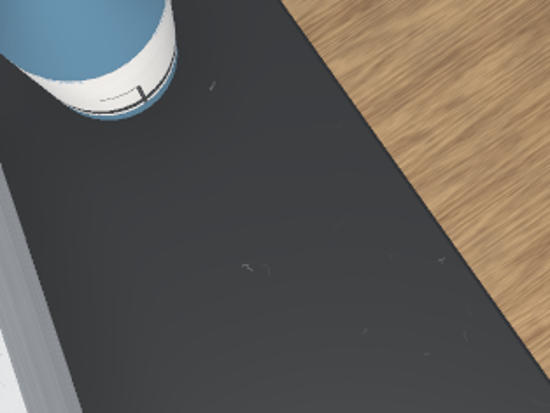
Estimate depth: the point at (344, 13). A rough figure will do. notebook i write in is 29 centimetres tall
about 97 centimetres
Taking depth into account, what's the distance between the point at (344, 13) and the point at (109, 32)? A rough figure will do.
about 82 centimetres
